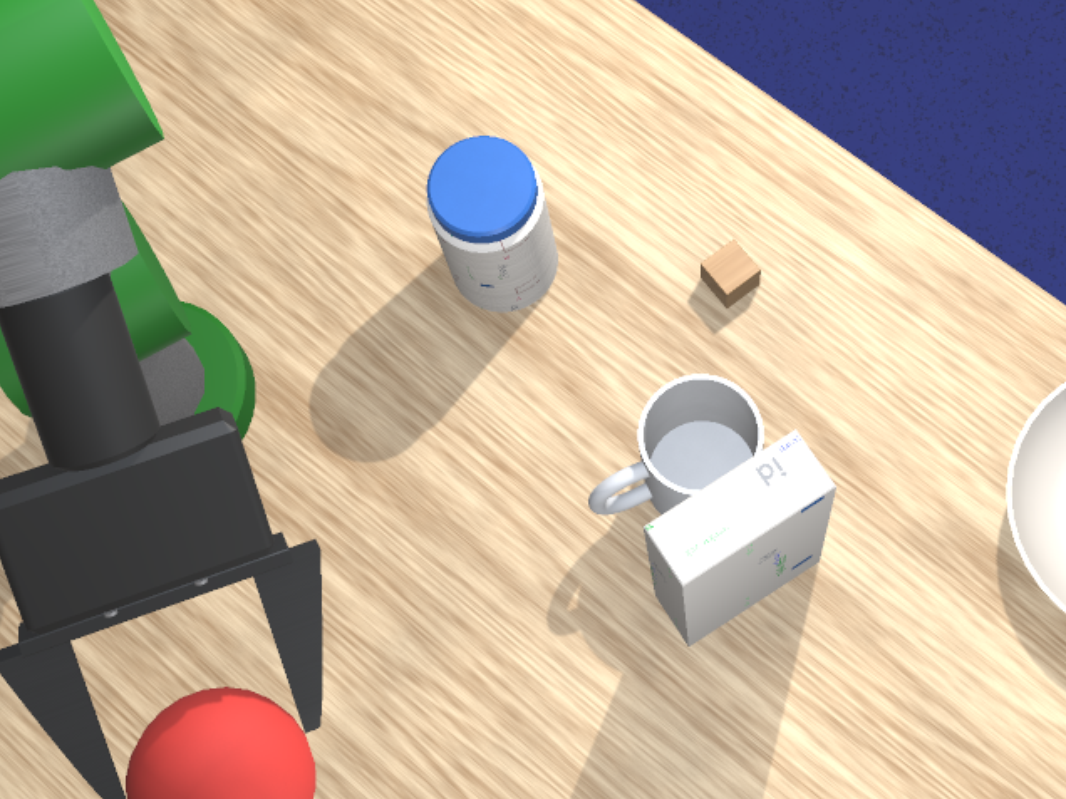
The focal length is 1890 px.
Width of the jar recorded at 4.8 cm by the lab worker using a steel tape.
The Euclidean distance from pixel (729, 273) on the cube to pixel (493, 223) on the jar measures 12.6 cm.
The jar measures 4.8 cm across.
